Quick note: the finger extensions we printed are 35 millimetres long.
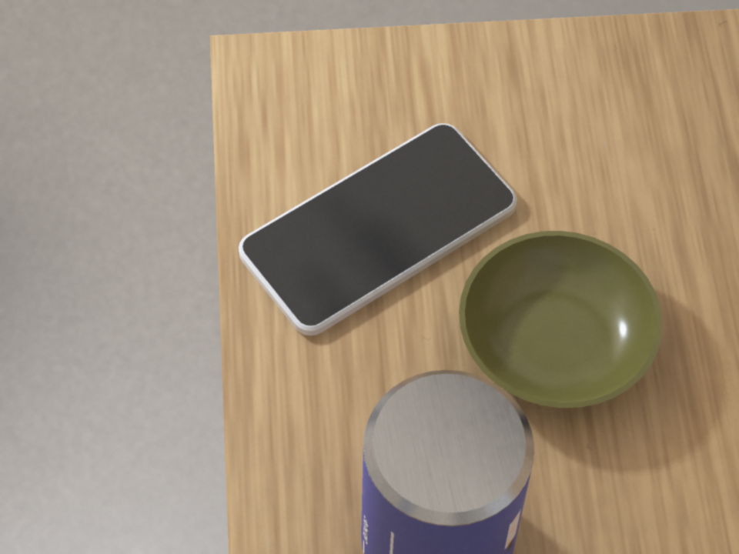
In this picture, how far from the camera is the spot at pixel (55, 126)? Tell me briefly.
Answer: 2033 millimetres or so.
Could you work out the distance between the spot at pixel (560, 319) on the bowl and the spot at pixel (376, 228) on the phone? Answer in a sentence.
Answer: That's roughly 109 millimetres.
